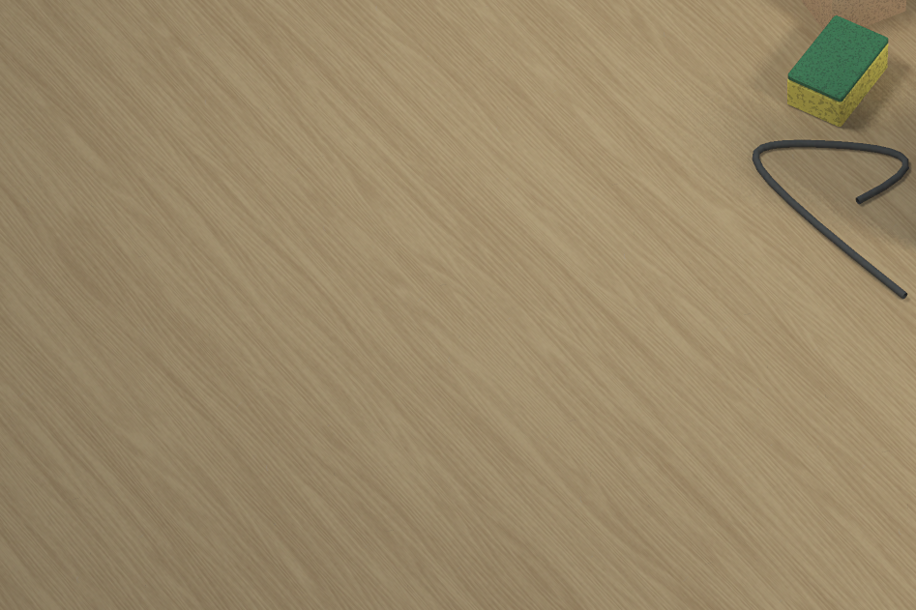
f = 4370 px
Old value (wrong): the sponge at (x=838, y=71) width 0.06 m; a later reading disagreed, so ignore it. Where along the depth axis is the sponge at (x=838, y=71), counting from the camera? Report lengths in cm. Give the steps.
Physical size: about 6.5 cm
Opposite edges: (809, 48), (866, 93)
Size in pixels = sqrt((866 - 809)^2 + (93 - 48)^2) = 73 px
Depth = focal length * physical size / size in pixels = 4370 * 6.5 / 73 = 389.1 cm
